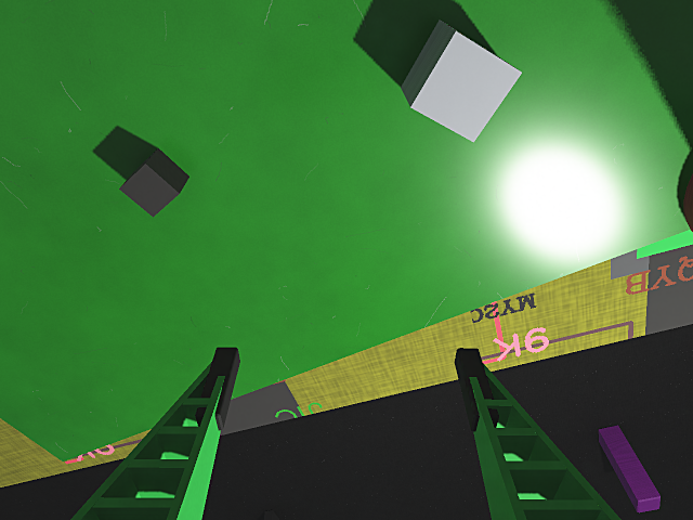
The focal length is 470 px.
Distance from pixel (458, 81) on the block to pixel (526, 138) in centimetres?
7.1
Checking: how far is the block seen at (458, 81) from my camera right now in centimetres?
20.1
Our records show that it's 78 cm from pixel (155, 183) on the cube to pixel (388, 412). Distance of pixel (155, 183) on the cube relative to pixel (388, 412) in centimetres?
78
